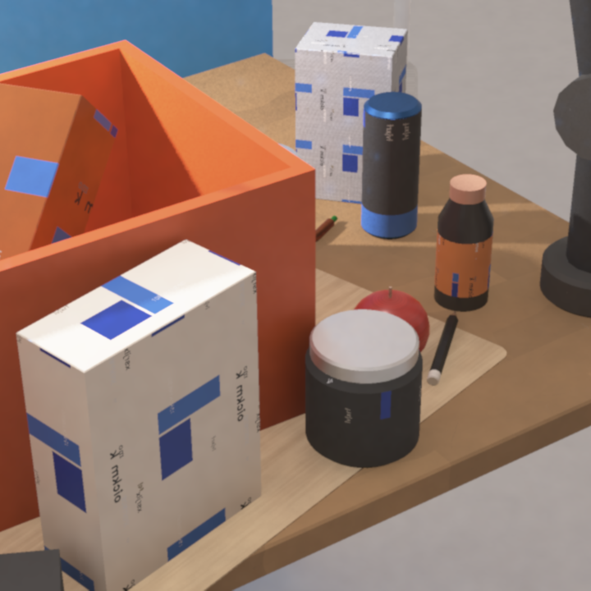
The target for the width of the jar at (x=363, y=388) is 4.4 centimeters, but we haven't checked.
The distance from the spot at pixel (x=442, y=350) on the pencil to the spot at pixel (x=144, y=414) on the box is 36.6 centimeters.
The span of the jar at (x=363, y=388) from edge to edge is 8.6 centimeters.
